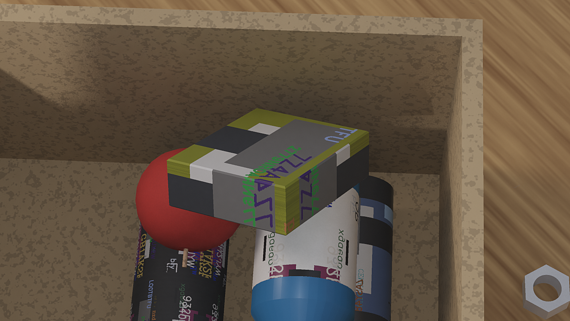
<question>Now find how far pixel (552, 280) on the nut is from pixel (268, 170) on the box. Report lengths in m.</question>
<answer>0.226</answer>
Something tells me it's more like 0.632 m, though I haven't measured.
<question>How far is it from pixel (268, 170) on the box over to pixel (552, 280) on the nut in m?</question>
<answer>0.226</answer>
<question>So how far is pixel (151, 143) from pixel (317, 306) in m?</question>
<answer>0.173</answer>
